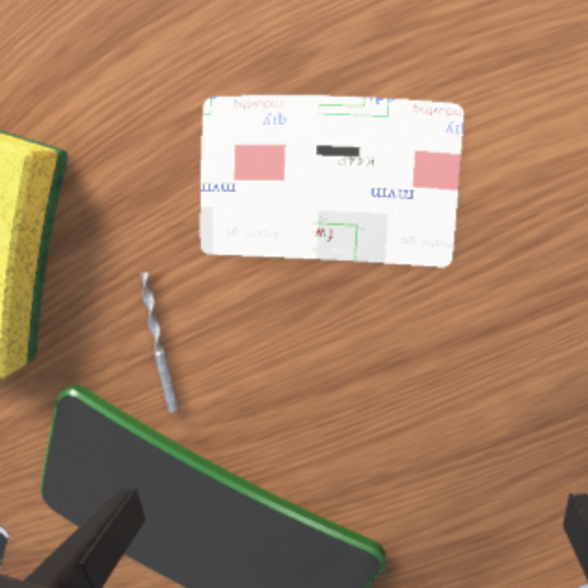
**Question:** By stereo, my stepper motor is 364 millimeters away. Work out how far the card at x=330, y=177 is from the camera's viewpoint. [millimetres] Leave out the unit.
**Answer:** 161

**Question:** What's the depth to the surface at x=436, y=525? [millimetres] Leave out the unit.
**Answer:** 186

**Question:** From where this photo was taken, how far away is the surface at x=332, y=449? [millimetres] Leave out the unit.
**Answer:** 185

